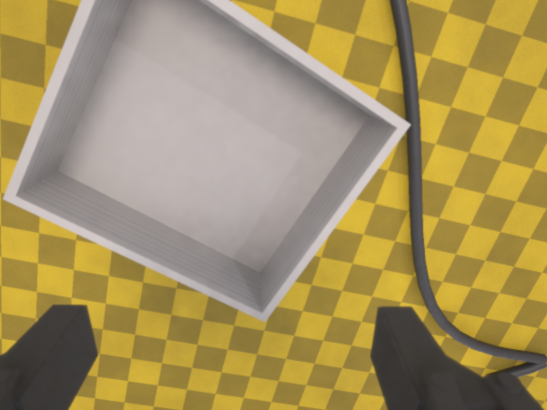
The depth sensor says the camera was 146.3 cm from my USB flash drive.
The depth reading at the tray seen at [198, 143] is 18.1 cm.
